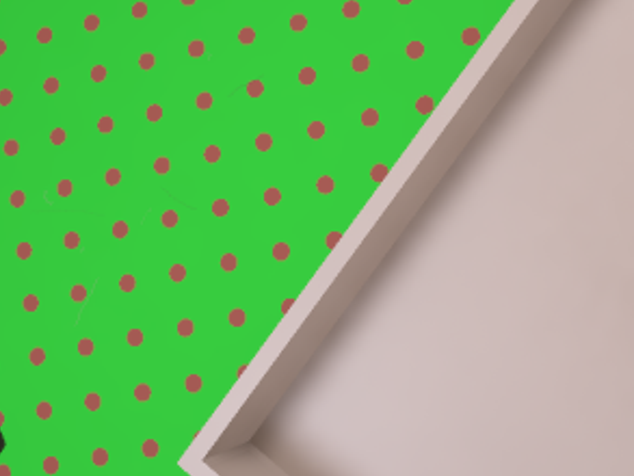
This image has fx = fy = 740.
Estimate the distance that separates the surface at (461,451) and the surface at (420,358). about 1.5 inches
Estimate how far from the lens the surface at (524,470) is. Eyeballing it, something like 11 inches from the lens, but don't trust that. about 10.7 inches
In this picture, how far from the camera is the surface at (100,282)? about 13.7 inches
